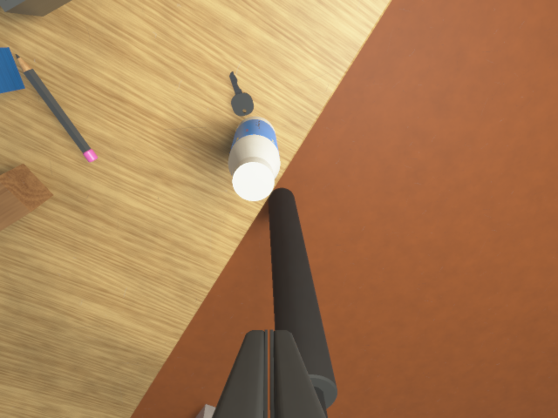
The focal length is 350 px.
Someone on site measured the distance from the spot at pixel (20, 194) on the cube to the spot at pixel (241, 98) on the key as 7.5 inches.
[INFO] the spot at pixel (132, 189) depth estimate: 12.1 inches
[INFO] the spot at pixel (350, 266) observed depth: 41 inches
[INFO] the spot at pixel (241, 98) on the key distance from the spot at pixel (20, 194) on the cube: 7.5 inches
